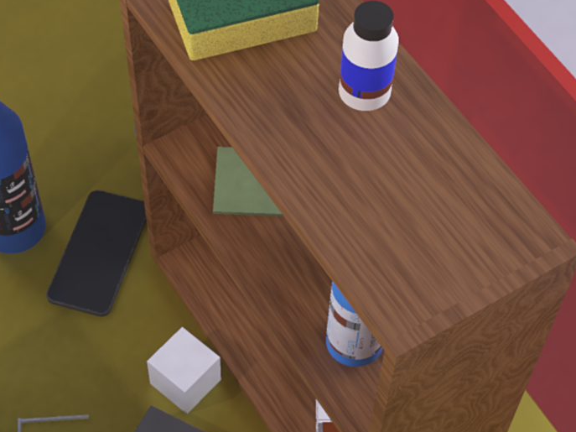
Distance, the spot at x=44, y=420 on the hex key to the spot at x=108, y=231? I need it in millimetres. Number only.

244

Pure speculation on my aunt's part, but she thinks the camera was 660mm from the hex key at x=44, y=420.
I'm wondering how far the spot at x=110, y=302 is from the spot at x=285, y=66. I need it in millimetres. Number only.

483

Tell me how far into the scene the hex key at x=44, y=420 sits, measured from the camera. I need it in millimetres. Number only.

1395

